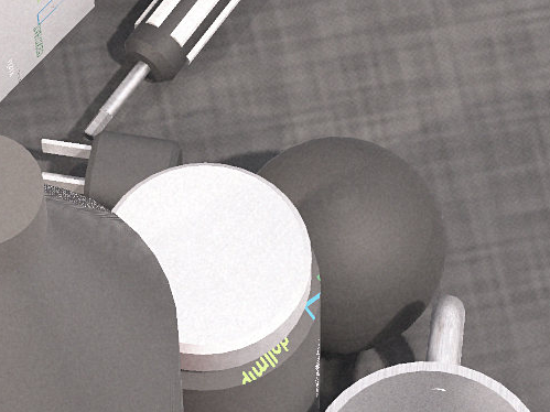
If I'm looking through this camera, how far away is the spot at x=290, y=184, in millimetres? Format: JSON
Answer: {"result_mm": 1179}
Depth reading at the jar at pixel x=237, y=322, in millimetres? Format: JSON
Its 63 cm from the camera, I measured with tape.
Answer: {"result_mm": 630}
